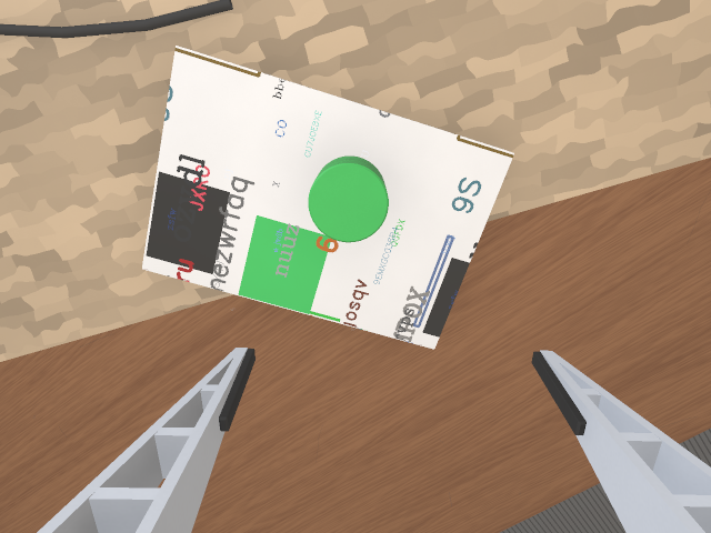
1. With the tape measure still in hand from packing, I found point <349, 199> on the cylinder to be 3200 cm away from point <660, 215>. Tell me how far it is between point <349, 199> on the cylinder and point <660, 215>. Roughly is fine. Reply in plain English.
3200 cm can't be right. It looks like about 19 cm.
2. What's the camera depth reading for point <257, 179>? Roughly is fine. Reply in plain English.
About 26 cm.
